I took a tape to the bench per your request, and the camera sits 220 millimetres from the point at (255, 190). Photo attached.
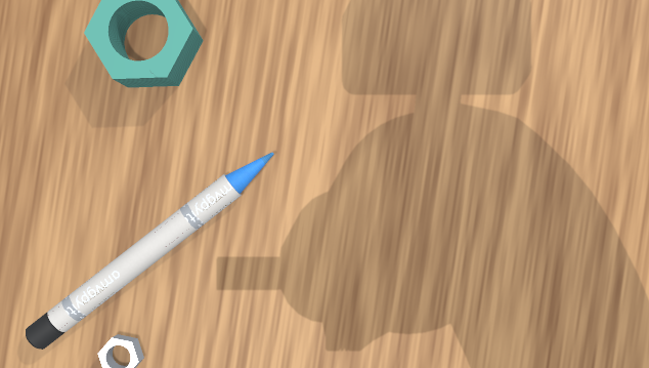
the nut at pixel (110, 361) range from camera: 216 millimetres
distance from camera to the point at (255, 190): 220 millimetres
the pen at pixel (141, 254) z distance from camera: 212 millimetres
